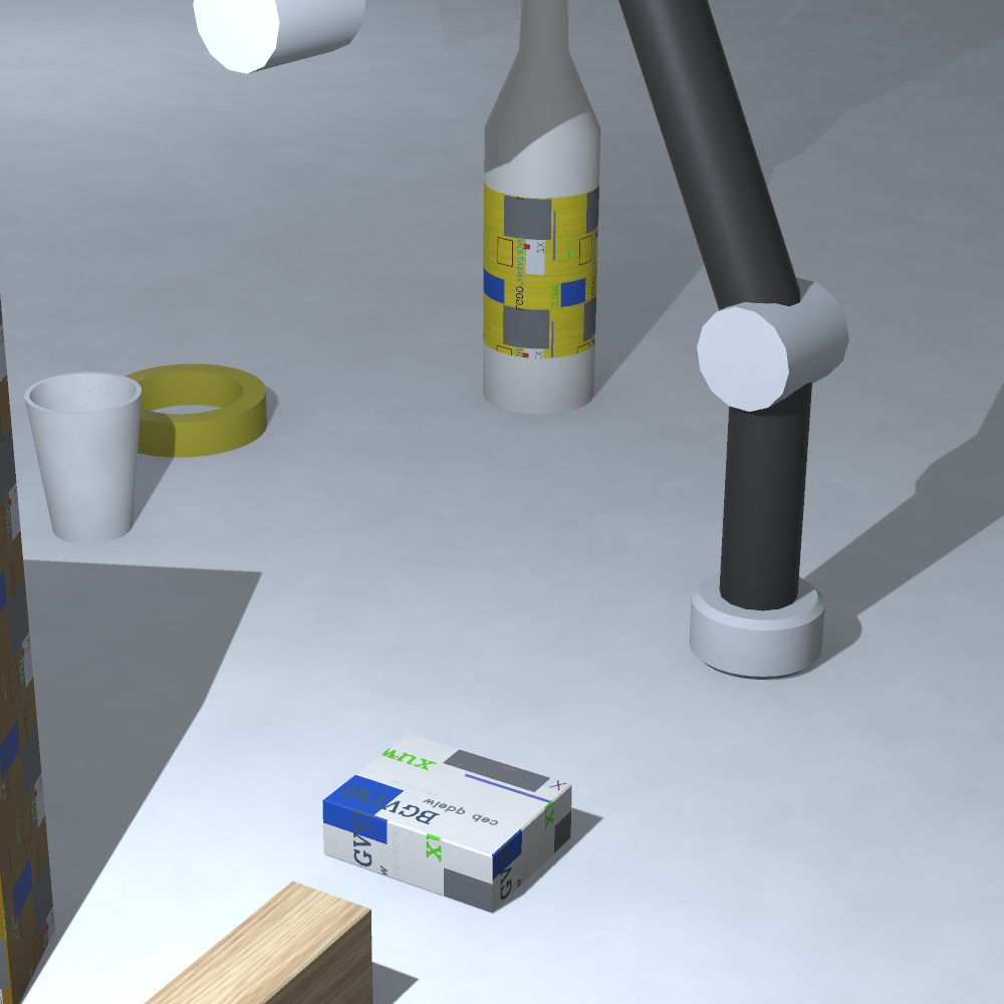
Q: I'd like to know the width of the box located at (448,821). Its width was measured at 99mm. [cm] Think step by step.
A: Real size ≈ 9.9 cm (as stated)
So the width is 9.9 cm.
